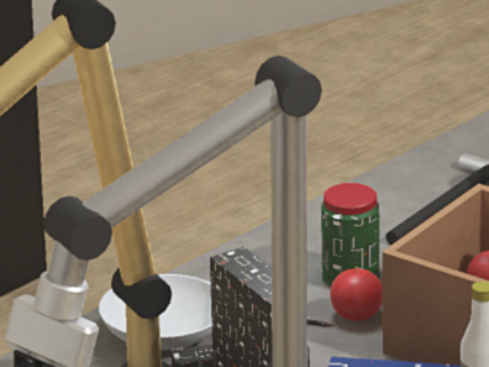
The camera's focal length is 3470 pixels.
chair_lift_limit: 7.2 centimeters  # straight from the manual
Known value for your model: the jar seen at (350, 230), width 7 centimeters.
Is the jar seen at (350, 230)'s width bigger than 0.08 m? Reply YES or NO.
NO

